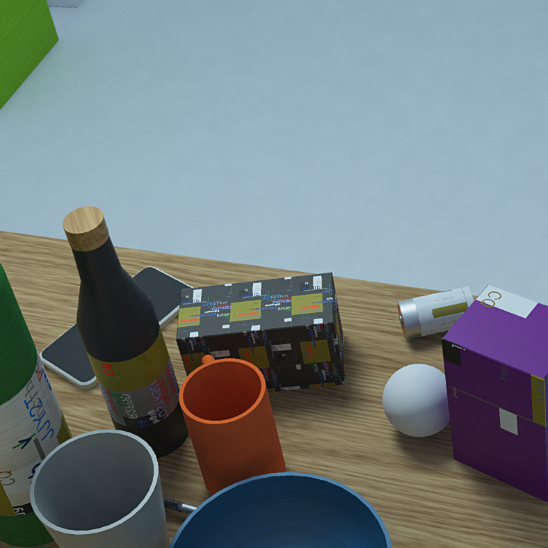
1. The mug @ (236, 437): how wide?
Probably around 64 mm.
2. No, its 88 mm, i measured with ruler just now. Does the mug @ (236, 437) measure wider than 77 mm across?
yes
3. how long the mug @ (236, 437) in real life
It's 134 mm long.
